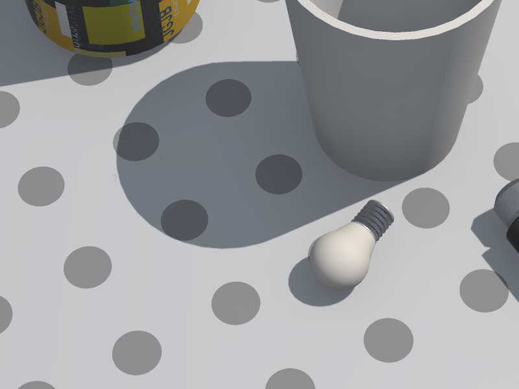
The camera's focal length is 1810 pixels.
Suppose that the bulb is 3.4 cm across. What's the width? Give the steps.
Real span ≈ 3.4 cm (from the question)
Answer: 3.4 cm
